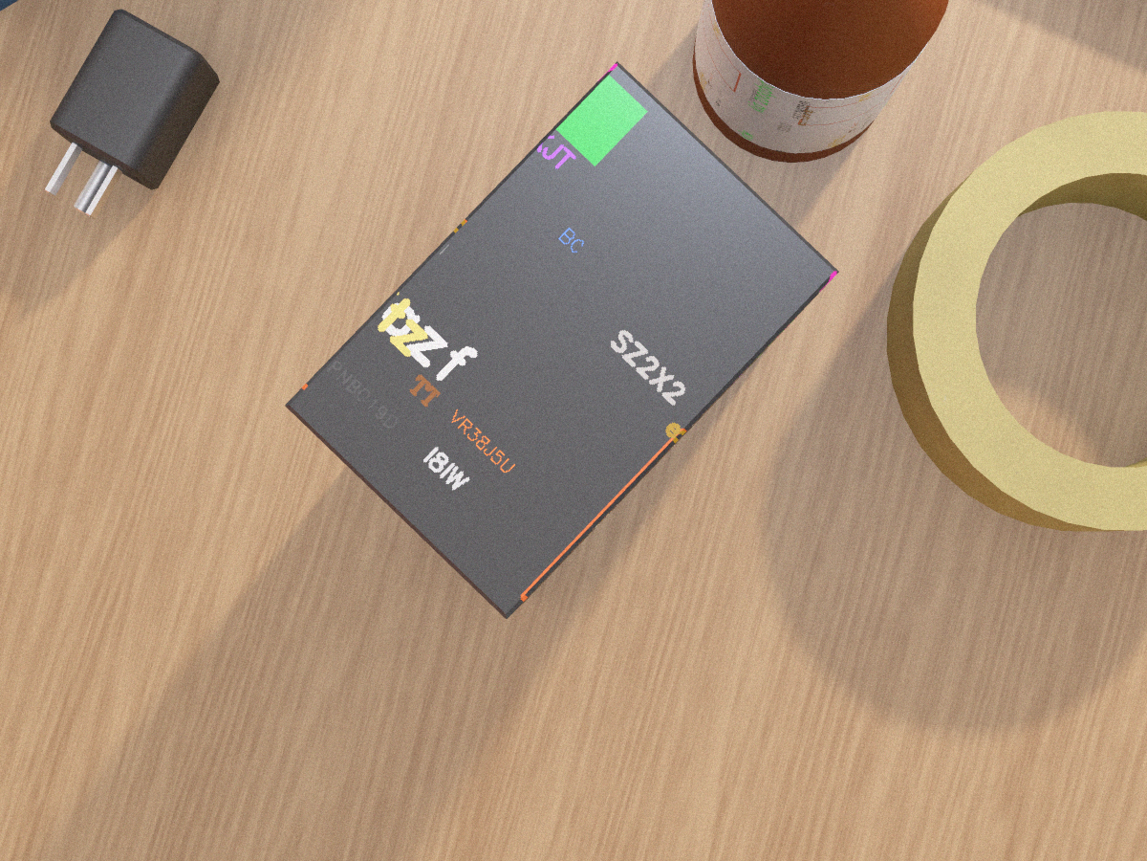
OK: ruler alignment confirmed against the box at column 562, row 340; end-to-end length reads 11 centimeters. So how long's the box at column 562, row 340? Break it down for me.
True size = 11.0 cm (your figure)
There's nothing to calculate: the length is 11.0 cm.
